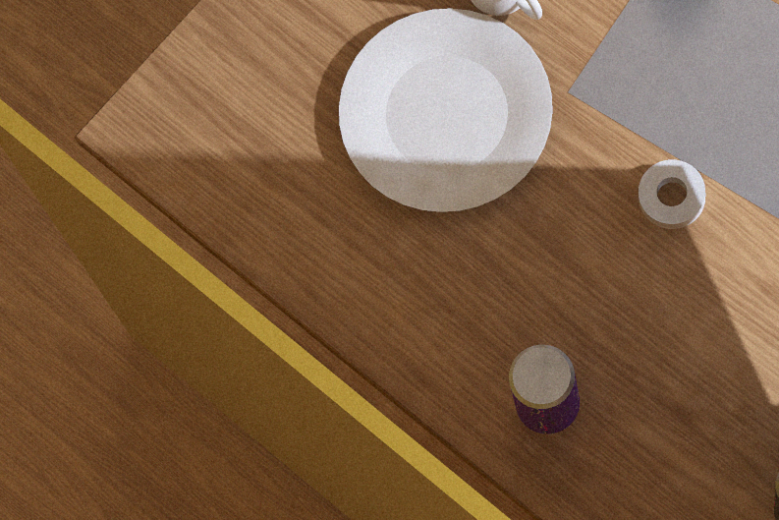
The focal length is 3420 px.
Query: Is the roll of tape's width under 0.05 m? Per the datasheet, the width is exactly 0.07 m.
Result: No.
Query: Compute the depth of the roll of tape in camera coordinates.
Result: 3.65 m.
